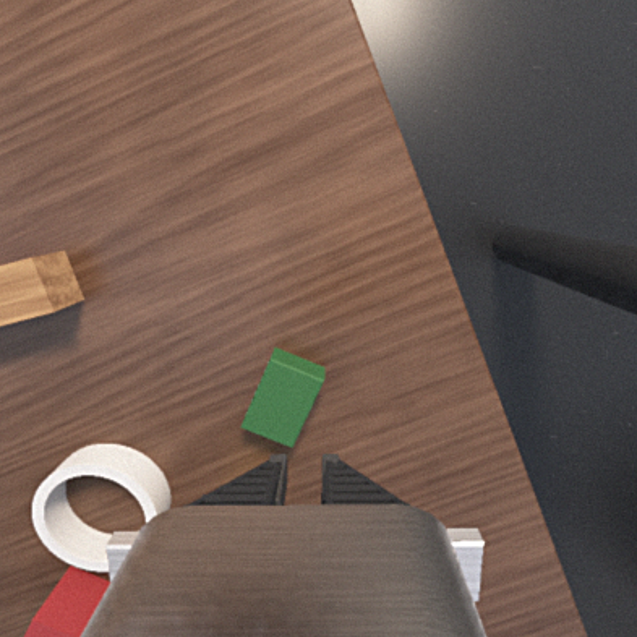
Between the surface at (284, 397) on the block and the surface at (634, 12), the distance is 106.6 cm.
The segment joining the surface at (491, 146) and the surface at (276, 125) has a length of 75.3 cm.
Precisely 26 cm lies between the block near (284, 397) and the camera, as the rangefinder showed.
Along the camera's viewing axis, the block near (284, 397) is 26 cm out.
